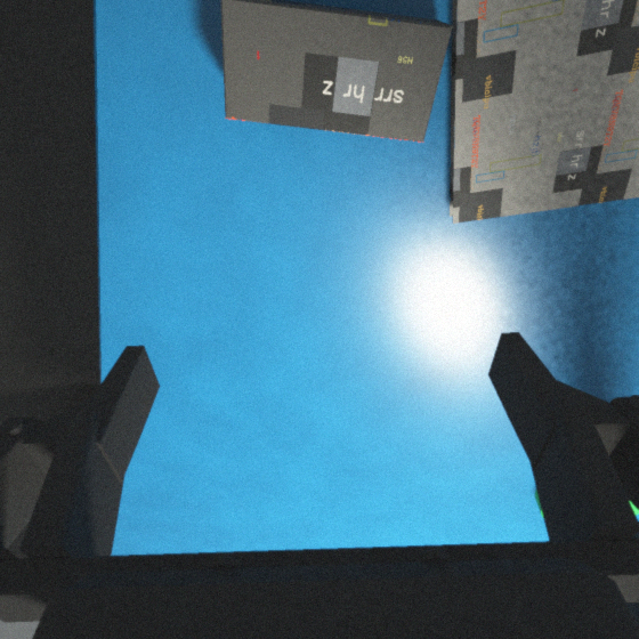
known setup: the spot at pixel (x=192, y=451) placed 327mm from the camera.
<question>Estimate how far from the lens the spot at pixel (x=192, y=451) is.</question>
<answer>327mm.</answer>
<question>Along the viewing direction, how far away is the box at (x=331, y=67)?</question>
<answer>134mm.</answer>
